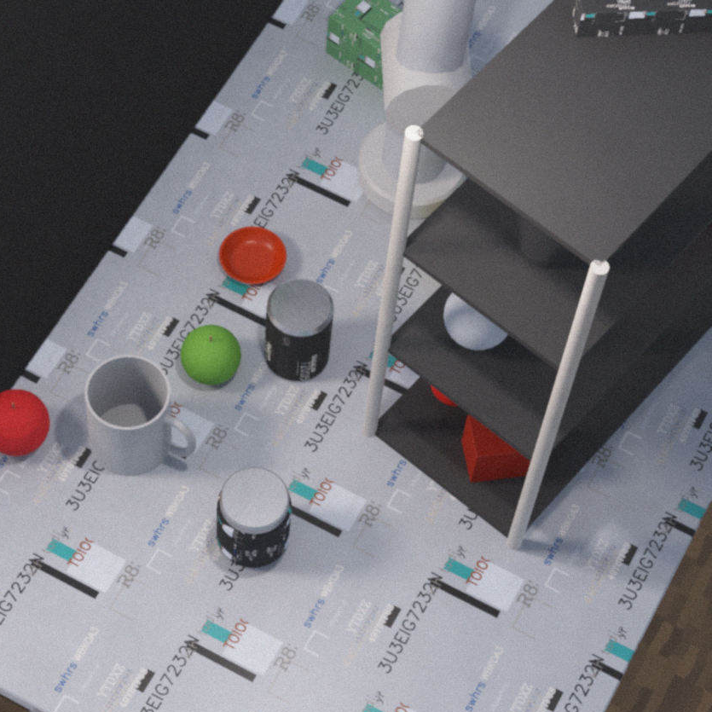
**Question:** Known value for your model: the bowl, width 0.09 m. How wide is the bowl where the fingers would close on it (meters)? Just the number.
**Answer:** 0.09

